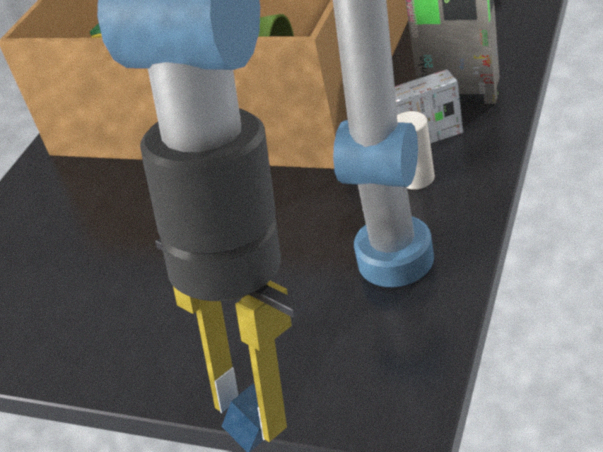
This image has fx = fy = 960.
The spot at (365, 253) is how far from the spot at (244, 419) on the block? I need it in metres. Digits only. 0.328
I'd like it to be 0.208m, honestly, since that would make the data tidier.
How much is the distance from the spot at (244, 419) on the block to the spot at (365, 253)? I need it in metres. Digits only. 0.328
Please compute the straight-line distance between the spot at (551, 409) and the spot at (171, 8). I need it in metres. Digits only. 1.501
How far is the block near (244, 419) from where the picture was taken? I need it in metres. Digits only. 0.637
